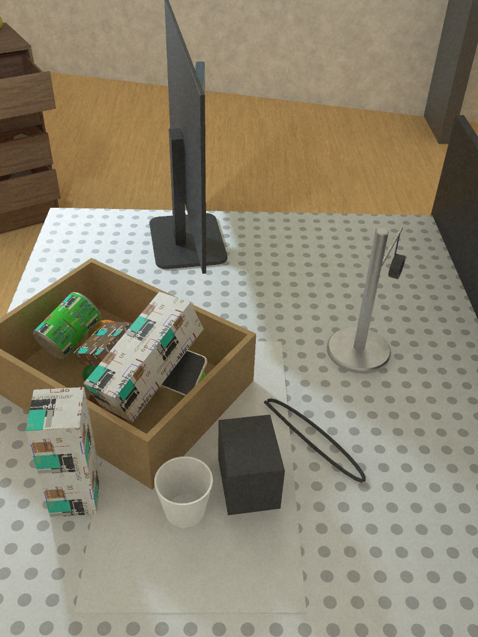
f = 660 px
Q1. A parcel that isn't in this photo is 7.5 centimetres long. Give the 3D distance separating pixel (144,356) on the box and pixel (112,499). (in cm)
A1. 23.2 centimetres

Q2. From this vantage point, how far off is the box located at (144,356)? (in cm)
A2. 105.4 centimetres

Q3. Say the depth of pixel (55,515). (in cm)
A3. 101.1 centimetres

